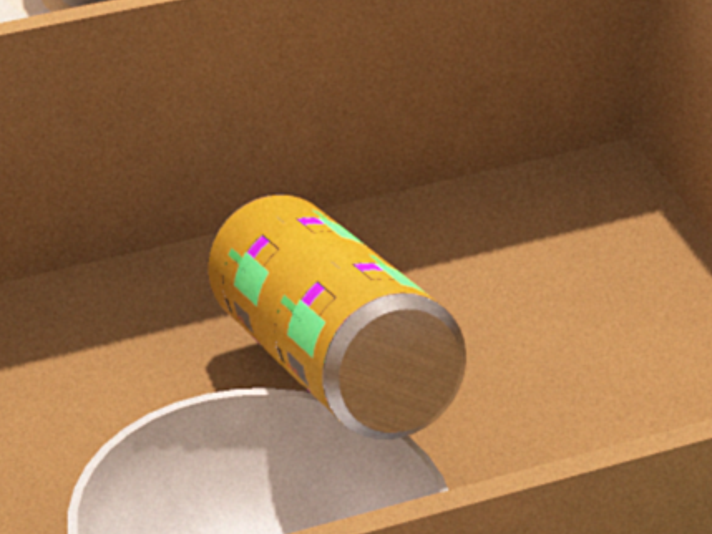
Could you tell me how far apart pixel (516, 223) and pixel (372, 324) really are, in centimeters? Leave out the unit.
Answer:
21
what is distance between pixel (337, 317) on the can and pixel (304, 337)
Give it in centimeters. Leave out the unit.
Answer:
2
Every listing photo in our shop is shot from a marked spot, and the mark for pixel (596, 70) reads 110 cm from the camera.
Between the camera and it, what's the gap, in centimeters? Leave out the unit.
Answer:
110
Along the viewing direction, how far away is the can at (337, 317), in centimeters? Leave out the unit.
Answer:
90
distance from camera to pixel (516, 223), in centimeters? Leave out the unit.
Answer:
108
